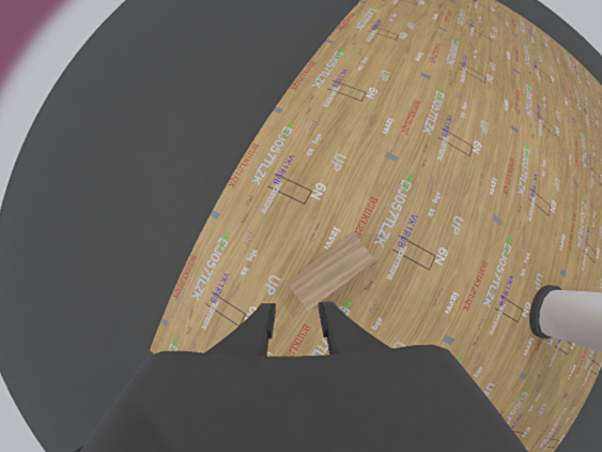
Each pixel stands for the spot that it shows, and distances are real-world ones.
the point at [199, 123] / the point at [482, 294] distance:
1492 millimeters
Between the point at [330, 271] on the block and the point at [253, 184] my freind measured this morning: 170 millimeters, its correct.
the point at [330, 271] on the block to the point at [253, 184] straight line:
170 millimeters
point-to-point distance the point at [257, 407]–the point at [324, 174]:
338 millimeters
